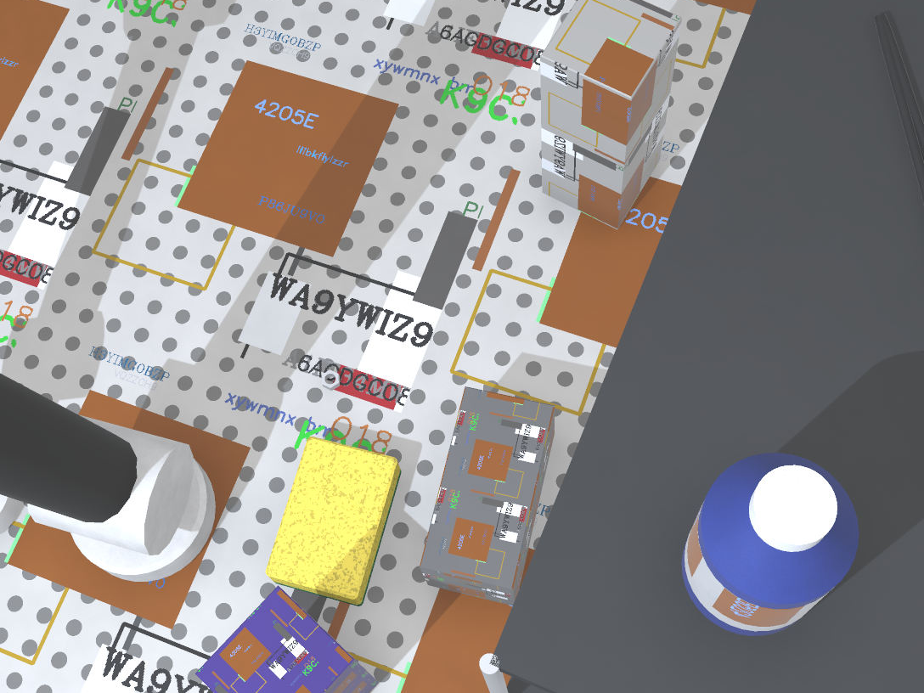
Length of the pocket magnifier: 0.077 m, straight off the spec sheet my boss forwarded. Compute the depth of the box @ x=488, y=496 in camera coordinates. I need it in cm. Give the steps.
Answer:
True span ≈ 14.0 cm
Edge pixels: (465, 594), (513, 397)
Span in the image = √((513 − 465)² + (594 − 397)²) = 203 px
Focal length ≈ 1360 px
Depth = focal length × true span ÷ span in the image = 1360 × 14.0 ÷ 203 = 93.8 cm
